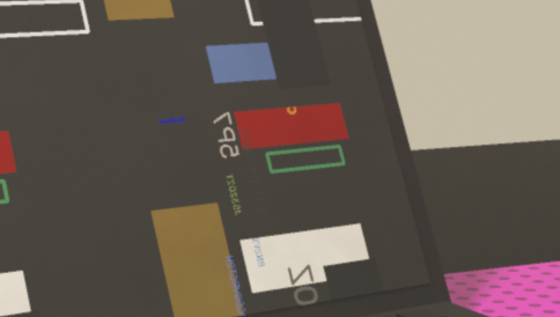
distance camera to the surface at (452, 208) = 4.026 m
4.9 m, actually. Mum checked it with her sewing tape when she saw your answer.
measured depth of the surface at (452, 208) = 4.9 m
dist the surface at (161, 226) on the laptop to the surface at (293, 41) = 0.143 m
